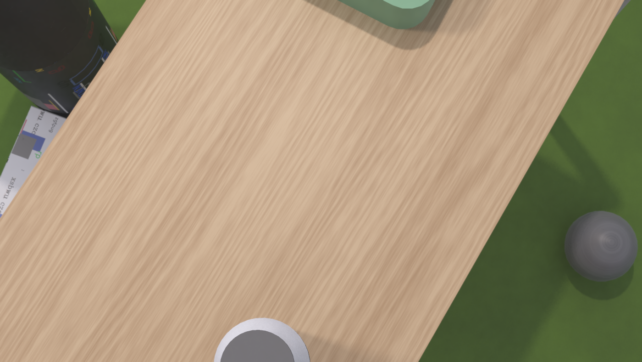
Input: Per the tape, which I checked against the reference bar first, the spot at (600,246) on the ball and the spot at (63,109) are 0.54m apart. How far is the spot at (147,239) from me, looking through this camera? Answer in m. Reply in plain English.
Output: The depth is 0.629m.
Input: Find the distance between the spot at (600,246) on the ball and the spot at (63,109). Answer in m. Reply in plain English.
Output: I get 0.54m.
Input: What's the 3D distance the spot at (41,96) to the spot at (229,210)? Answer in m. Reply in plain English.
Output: I get 0.336m.
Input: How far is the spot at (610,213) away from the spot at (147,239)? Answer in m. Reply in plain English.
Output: 0.502m
